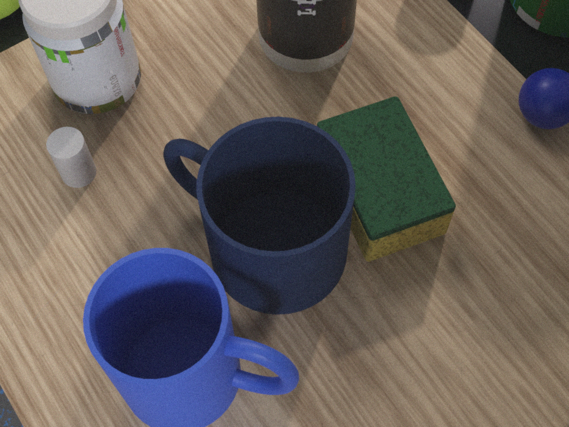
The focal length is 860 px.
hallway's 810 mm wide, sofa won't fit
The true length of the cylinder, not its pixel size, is 43 mm.
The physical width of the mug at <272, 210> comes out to 87 mm.
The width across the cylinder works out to 23 mm.
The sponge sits 519 mm from the camera.
